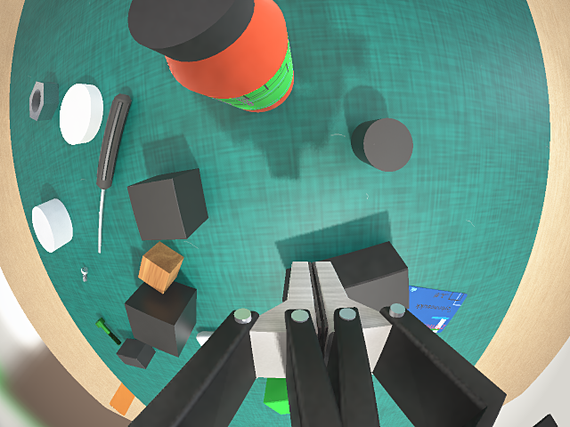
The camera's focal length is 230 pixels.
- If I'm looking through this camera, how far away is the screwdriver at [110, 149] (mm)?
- Depth: 133 millimetres.
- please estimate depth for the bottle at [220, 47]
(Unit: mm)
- Approximately 45 millimetres.
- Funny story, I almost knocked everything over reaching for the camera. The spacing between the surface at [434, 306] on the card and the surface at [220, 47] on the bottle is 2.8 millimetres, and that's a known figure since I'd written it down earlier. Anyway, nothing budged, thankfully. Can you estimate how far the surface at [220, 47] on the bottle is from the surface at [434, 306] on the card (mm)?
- That 2.8 millimetres doesn't fit this picture. I'd estimate 238 millimetres.
